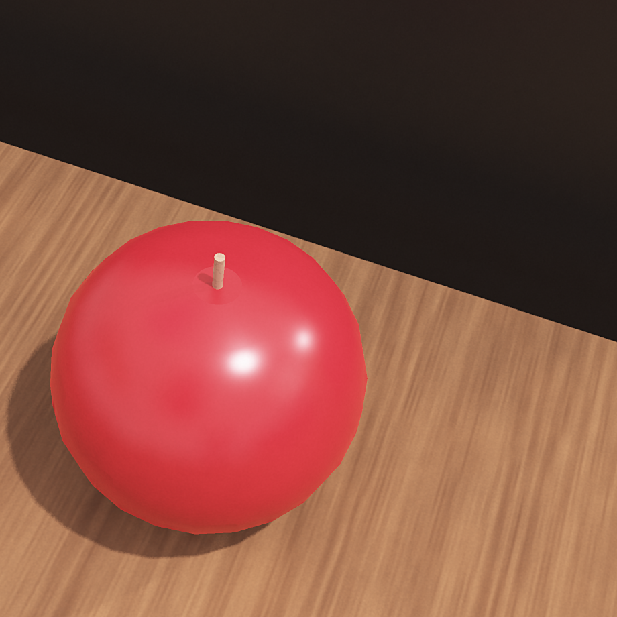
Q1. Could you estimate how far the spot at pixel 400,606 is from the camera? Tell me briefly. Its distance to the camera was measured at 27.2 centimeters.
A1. Depth: 27.2 centimeters.

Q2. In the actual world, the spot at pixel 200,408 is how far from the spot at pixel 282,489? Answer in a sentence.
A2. It comes to 2.8 centimeters.

